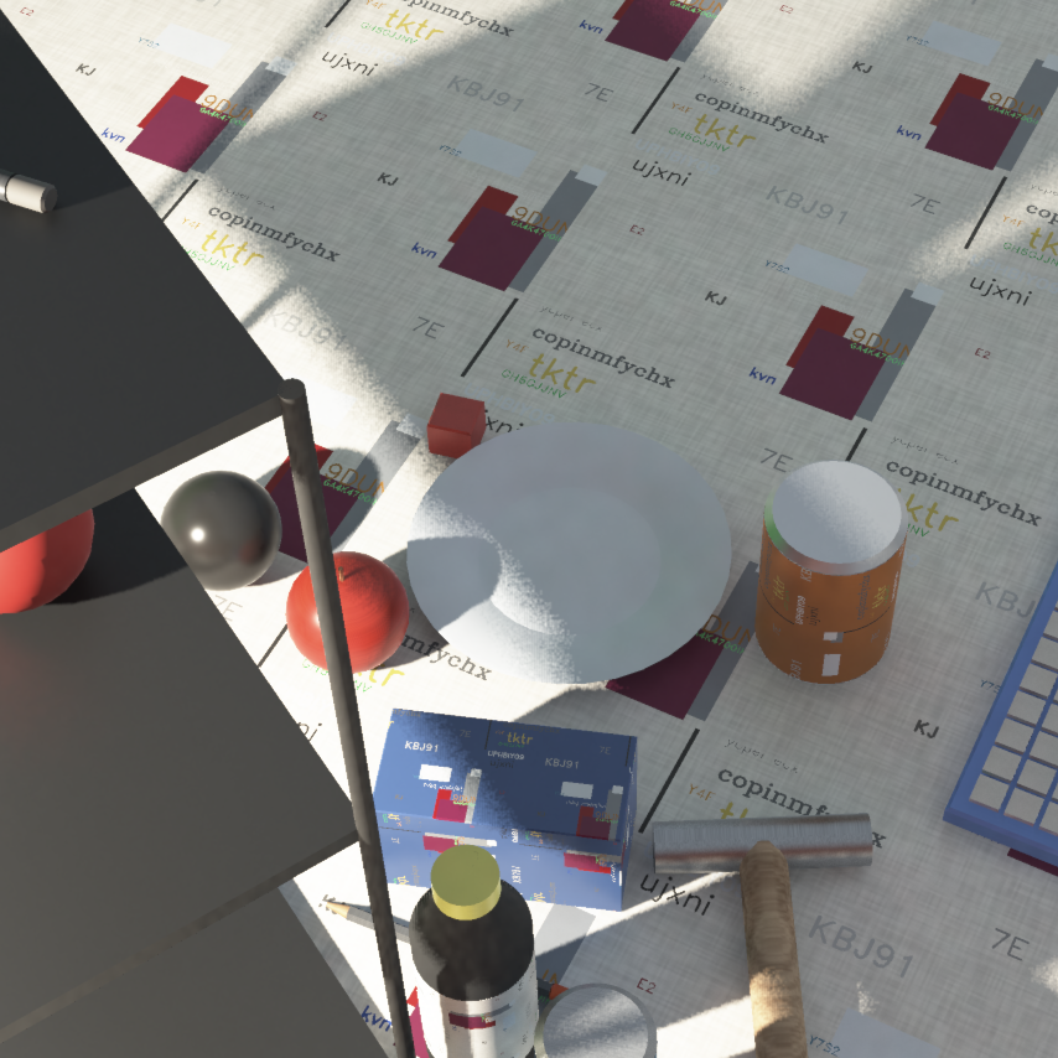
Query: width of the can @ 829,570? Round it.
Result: Approximately 0.07 meters.
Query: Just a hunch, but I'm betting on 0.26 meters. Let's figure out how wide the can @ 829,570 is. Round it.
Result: Maybe 0.07 meters.
